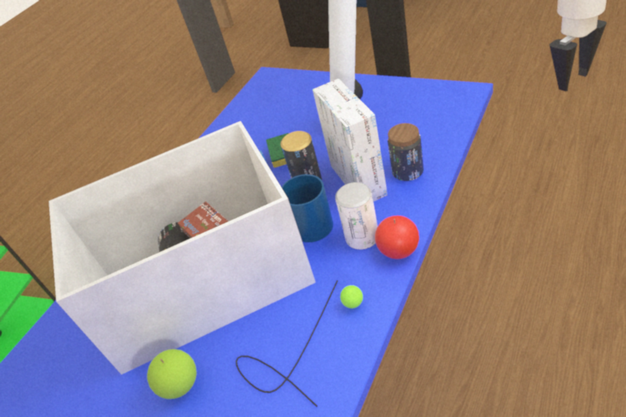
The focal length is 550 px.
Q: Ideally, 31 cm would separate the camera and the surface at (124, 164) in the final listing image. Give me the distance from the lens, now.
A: 306.3 cm
